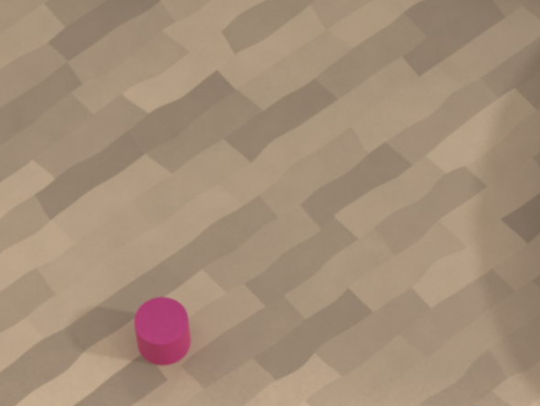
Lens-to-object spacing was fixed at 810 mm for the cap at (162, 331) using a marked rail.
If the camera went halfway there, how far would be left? 405 mm
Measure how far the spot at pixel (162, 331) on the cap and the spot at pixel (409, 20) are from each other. 132 mm
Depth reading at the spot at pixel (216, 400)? 812 mm
